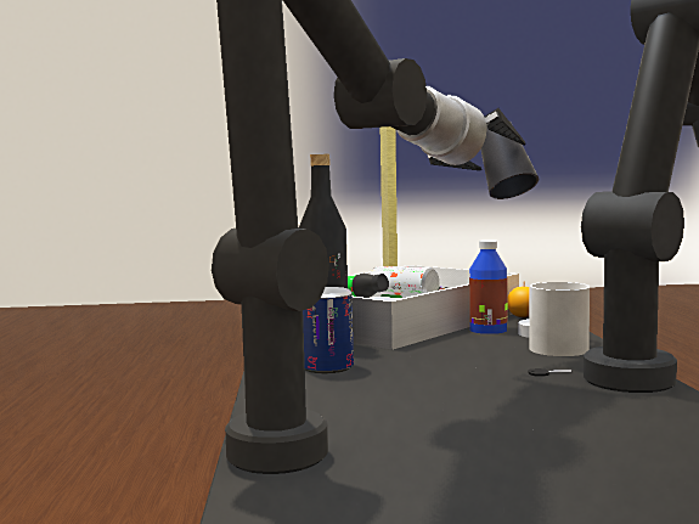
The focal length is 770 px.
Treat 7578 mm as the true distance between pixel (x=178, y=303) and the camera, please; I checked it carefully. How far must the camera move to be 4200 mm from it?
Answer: Going by the figure you gave, it's 3378 mm.
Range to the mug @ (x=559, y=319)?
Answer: That's 1489 mm.
